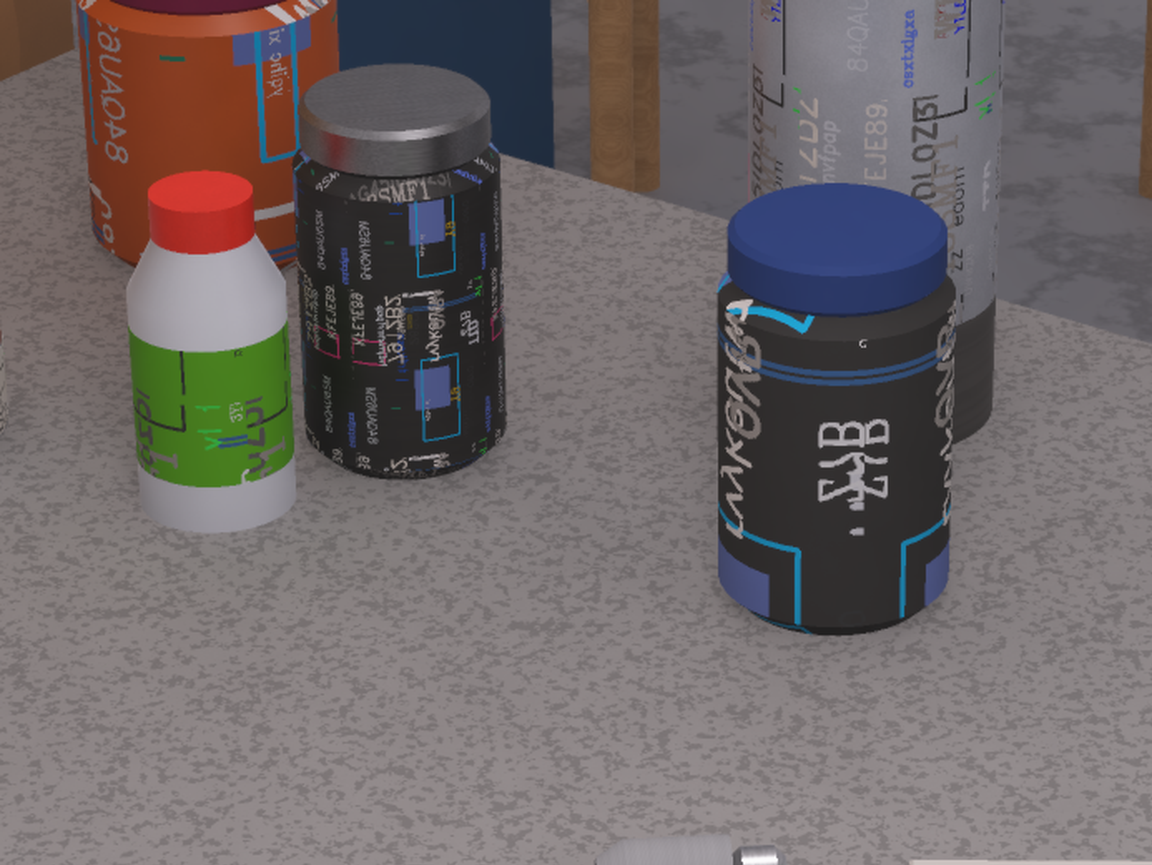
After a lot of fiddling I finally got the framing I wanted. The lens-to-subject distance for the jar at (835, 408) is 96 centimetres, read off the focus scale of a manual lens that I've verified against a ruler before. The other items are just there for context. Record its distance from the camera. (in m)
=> 0.96 m
